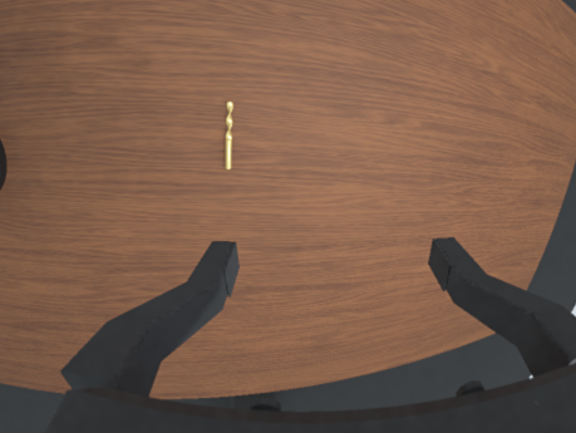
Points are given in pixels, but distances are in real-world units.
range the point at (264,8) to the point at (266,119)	0.112 m
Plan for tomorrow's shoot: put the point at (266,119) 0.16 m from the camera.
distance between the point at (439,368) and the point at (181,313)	2.921 m
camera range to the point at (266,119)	0.318 m
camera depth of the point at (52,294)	0.334 m
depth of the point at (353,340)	0.499 m
